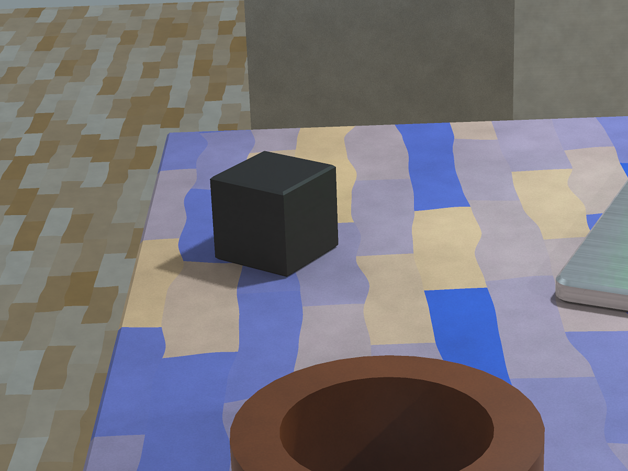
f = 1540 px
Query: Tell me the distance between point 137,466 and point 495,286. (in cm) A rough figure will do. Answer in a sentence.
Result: A straight line from point 137,466 to point 495,286 would be 23 cm long.
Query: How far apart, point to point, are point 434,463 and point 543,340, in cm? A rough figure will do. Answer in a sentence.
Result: A straight line from point 434,463 to point 543,340 would be 14 cm long.
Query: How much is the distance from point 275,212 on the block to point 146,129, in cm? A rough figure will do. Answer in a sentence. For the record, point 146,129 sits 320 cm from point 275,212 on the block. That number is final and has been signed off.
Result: A string stretched from point 275,212 on the block to point 146,129 would measure 320 cm.
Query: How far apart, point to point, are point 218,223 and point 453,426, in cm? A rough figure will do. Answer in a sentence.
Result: Measured in 3D, the distance from point 218,223 to point 453,426 is 26 cm.
